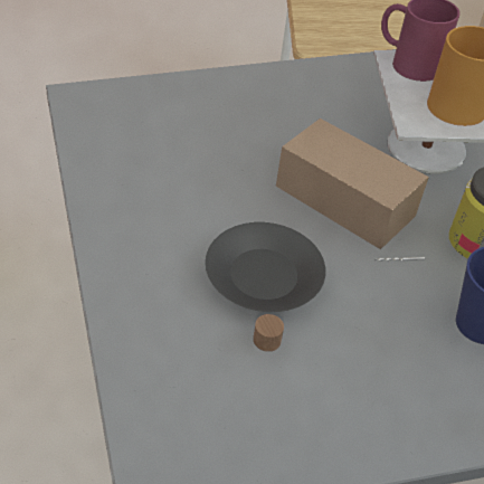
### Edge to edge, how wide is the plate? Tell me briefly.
Approximately 15.7 centimetres.

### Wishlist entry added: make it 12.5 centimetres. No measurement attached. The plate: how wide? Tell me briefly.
Close to 15.7 centimetres.

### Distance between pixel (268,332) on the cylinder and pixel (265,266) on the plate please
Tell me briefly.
The distance is about 13.3 centimetres.

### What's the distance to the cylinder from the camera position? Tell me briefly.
Maybe 100.7 centimetres.

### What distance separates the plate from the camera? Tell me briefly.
About 111.5 centimetres from the camera.

